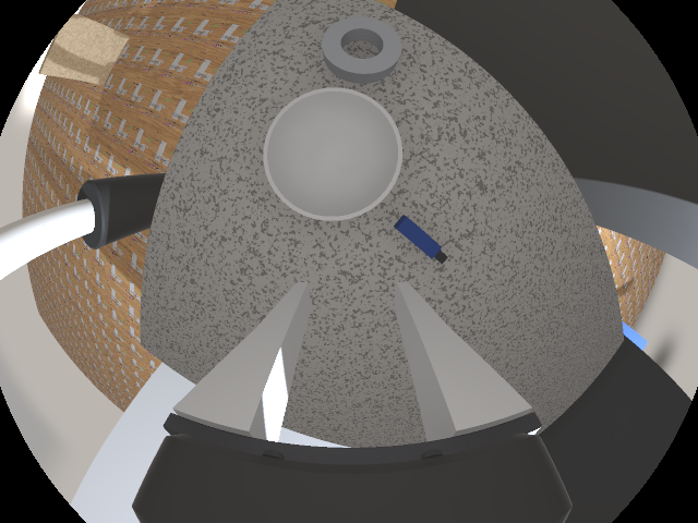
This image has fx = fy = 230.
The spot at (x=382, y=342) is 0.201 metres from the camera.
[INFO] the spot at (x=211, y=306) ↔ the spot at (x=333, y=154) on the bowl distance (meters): 0.171
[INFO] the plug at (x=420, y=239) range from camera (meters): 0.157
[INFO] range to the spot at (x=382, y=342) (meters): 0.201
